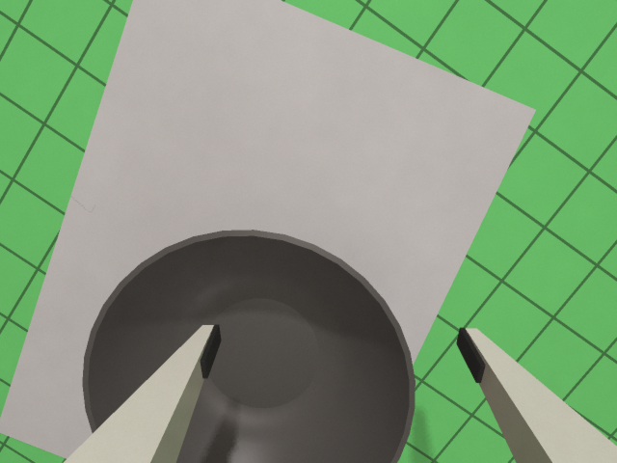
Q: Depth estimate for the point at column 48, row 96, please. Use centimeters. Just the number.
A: 21.4
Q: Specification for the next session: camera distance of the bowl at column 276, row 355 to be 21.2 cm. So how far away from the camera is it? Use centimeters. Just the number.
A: 22.5
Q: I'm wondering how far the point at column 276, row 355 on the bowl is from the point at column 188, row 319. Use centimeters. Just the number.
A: 5.9
